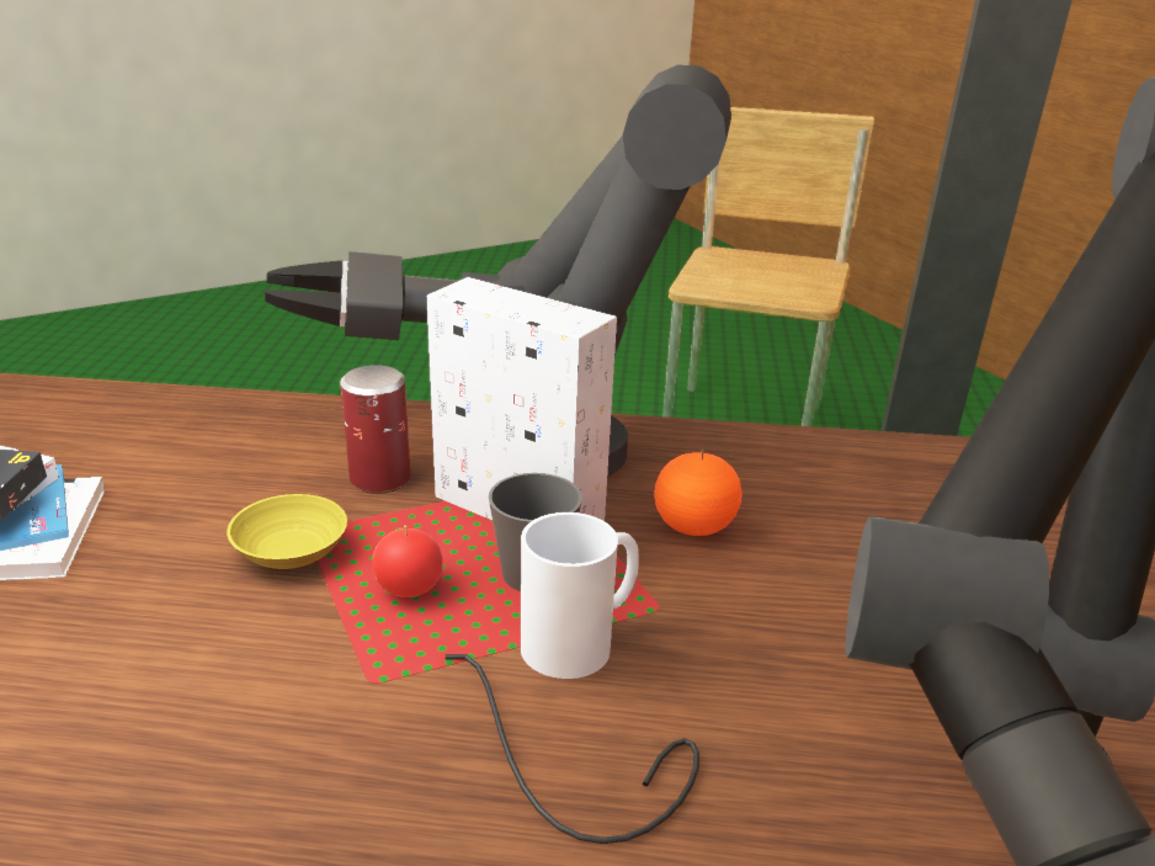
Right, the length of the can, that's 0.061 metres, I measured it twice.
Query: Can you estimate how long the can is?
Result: The answer is 0.061 metres.
